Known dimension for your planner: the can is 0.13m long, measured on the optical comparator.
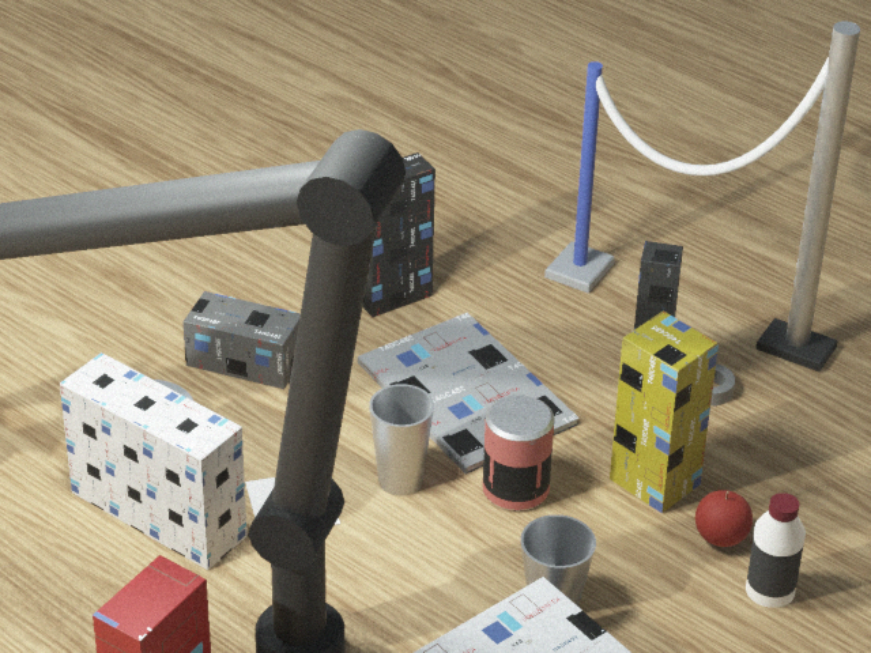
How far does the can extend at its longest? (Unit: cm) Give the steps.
Physical size ≈ 13.0 cm (from the question)
So the length is 13.0 cm.
